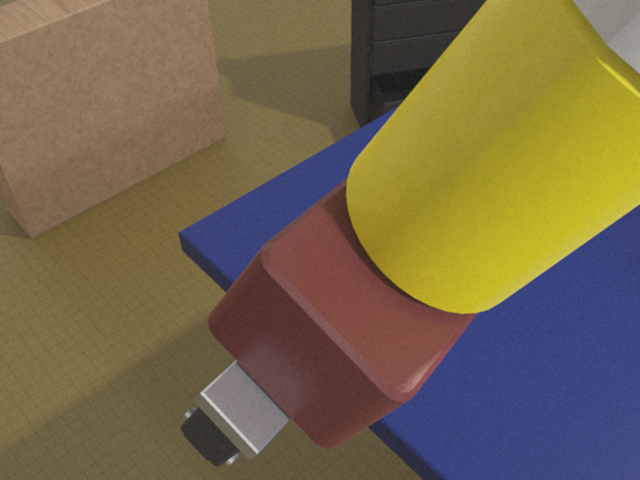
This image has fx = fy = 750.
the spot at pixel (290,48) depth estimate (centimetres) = 230.9
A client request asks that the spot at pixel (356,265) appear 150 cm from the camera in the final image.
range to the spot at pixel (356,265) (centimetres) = 16.6
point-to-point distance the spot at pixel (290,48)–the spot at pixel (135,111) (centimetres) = 71.3
